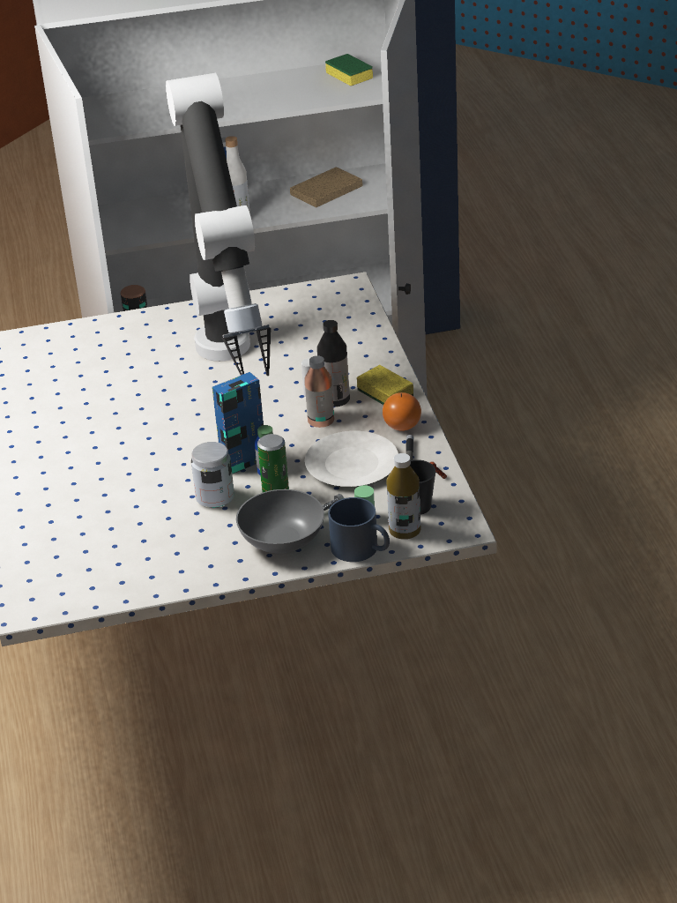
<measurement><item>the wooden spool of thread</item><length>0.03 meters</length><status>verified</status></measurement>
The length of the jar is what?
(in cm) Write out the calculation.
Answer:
Distance ≈ 347.0 cm
Edge pixels: (208, 442), (216, 507)
Apparent size = sqrt((216 - 208)^2 + (507 - 442)^2) = 65 px
Focal length ≈ 1780 px
Actual size = distance * apparent size / focal length = 347.0 * 65 / 1780 = 12.7 cm
